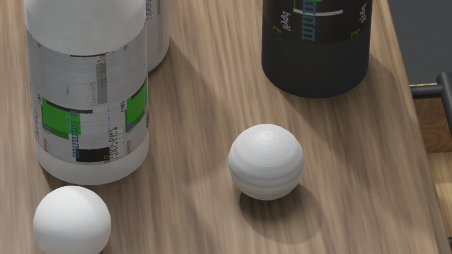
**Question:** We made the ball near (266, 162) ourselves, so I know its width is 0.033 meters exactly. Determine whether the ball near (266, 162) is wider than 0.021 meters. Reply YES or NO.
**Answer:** YES

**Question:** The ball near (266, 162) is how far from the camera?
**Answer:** around 0.982 meters

